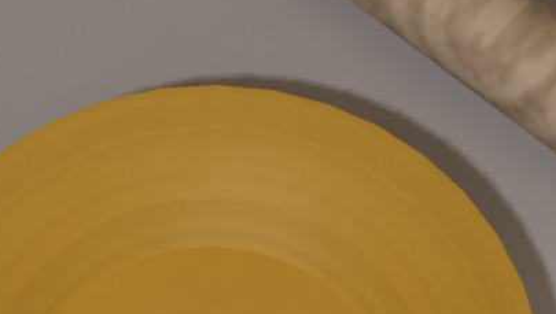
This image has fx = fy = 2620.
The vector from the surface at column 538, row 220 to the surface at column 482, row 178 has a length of 0.6 inches.
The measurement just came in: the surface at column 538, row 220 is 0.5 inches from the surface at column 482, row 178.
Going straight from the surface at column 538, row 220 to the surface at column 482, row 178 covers 0.5 inches.
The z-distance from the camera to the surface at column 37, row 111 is 18.7 inches.
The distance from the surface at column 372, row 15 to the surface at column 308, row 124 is 1.2 inches.
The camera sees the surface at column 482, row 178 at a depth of 18.4 inches.
